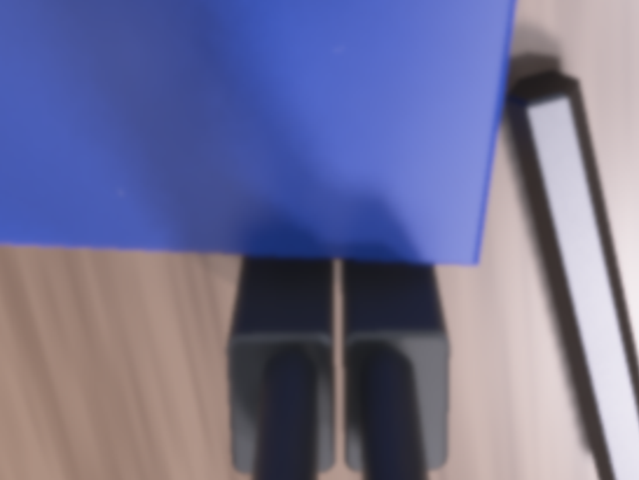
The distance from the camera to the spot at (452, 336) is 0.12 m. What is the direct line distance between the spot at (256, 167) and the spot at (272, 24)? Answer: 0.012 m
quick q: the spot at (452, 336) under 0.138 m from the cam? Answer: yes
